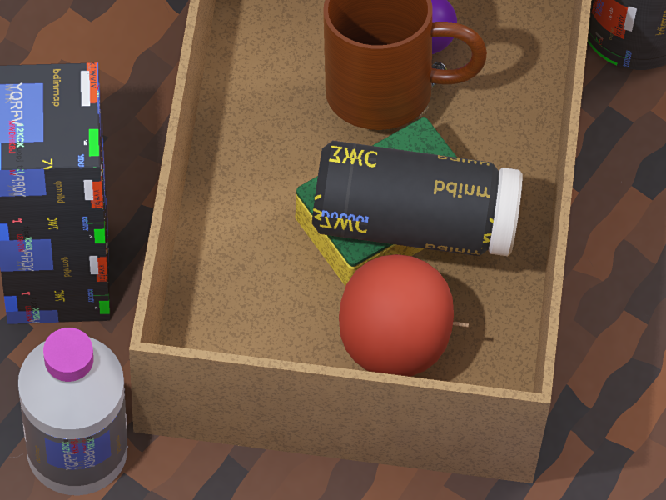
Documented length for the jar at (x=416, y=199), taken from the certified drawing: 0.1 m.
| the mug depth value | 1.54 m. |
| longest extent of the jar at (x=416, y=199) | 0.1 m. |
